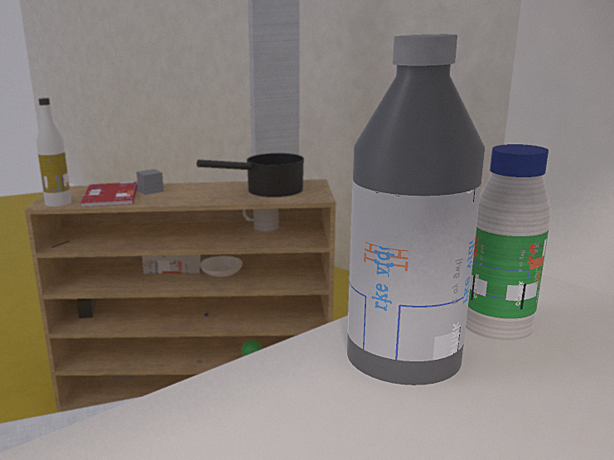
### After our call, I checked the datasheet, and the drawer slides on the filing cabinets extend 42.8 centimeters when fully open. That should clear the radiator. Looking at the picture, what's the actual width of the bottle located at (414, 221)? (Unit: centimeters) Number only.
6.3

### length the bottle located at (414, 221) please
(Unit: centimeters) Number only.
18.1

